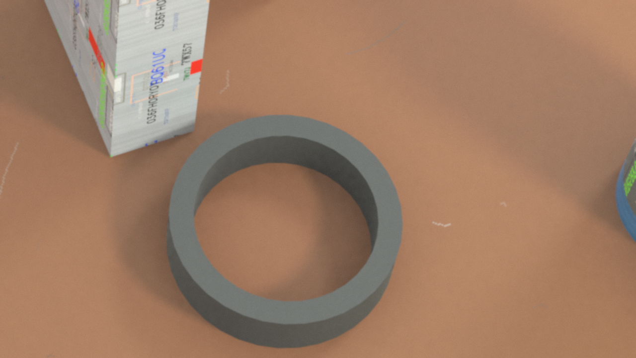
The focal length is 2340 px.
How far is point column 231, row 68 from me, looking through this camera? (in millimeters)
1014
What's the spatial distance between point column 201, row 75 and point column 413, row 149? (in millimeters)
97
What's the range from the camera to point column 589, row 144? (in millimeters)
1015
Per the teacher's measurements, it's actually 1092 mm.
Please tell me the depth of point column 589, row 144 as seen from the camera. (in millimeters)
1092
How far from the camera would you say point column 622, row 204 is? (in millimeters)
1070
